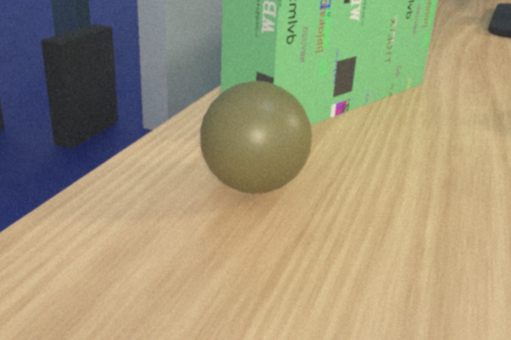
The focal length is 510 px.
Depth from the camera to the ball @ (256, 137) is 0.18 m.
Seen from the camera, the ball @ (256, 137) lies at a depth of 0.18 m.
